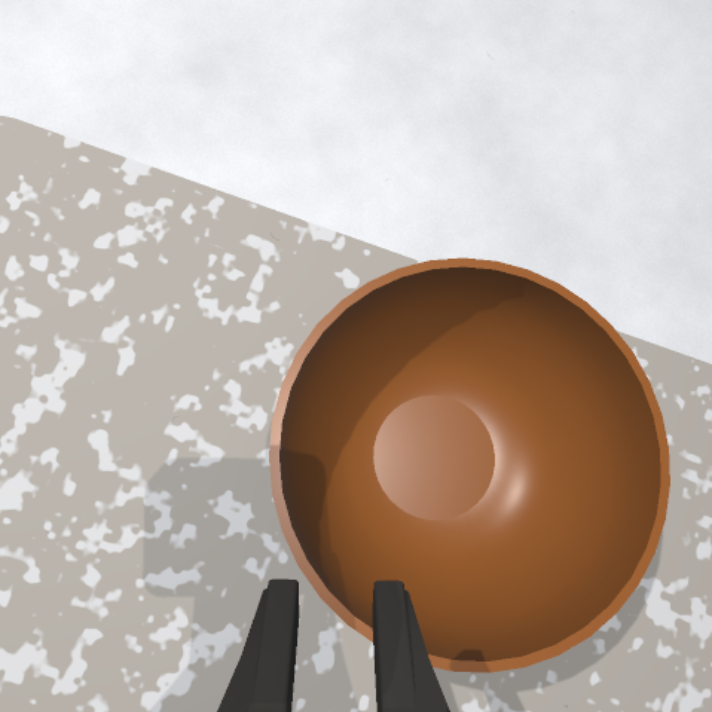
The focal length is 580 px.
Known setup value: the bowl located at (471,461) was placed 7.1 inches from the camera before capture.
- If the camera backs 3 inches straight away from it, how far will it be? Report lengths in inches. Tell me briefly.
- Going by the figure you gave, it's 10.1 inches.
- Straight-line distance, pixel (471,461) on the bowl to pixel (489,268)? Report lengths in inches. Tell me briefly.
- Straight-line distance, pixel (471,461) on the bowl to pixel (489,268): 2.5 inches.
